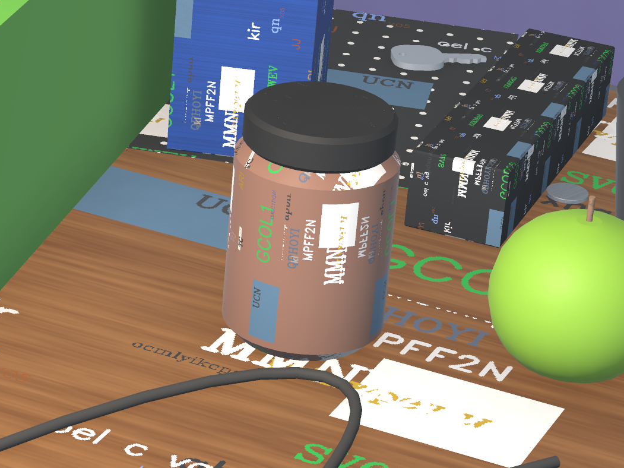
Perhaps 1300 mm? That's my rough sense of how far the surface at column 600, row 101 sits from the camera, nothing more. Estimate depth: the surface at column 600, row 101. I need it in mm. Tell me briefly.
The distance from the camera to the surface at column 600, row 101 is 1324 mm.

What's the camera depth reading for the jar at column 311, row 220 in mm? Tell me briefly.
The range from the camera to the jar at column 311, row 220 is 1052 mm.

